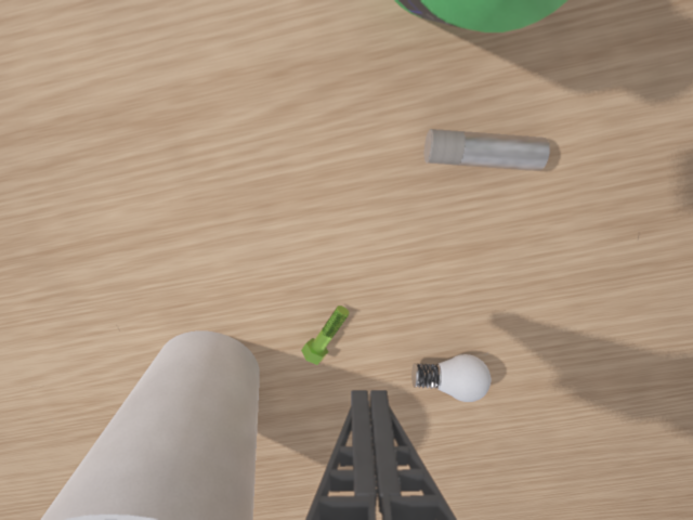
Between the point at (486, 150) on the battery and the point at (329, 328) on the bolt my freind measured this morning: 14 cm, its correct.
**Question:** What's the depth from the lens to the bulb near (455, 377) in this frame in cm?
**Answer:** roughly 28.7 cm

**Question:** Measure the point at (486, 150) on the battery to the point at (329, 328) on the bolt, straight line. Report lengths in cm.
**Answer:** 14 cm

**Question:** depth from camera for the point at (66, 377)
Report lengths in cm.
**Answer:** roughly 31.4 cm

